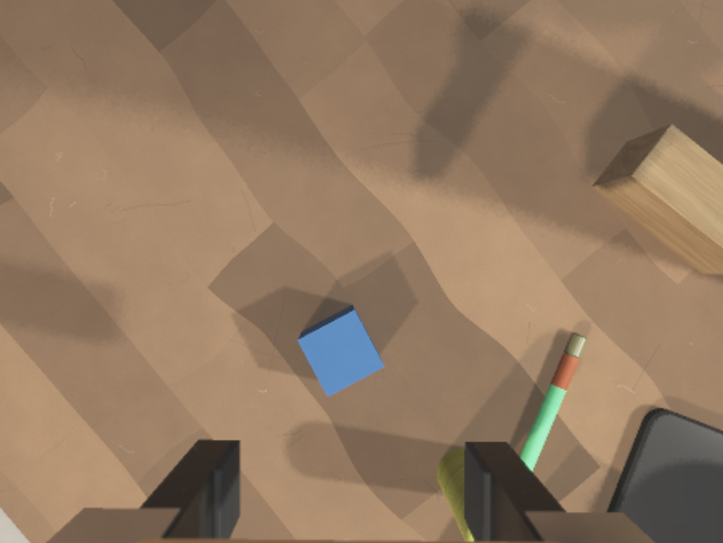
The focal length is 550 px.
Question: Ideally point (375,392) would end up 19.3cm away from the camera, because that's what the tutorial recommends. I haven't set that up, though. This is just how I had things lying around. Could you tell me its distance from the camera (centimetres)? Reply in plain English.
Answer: The range from the camera to point (375,392) is 28.2cm.

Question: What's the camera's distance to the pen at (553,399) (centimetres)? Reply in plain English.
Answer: Measured from the camera, the pen at (553,399) is 27.7cm away.

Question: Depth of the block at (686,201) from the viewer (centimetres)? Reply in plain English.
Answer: Along the camera's viewing axis, the block at (686,201) is 24.6cm out.

